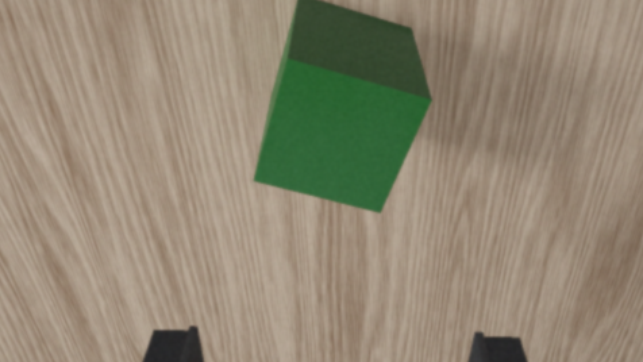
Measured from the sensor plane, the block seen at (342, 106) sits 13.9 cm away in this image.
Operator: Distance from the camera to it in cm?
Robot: 13.9 cm.
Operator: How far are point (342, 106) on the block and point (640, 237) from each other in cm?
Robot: Approx. 14.9 cm.
